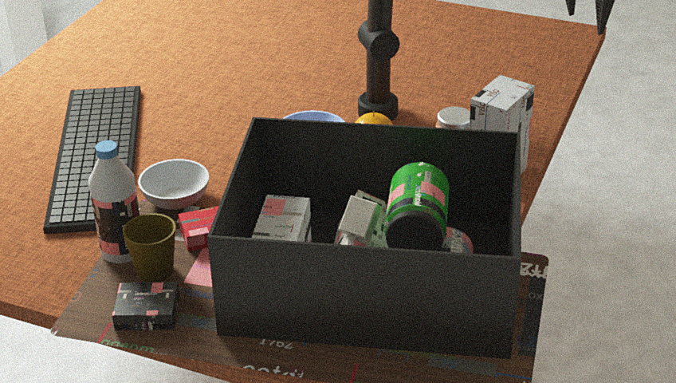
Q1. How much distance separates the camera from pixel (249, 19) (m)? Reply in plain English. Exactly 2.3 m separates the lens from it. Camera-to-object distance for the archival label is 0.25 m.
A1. You said it's 2.3 m.

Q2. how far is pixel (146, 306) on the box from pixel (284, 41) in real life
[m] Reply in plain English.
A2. I get 0.86 m.

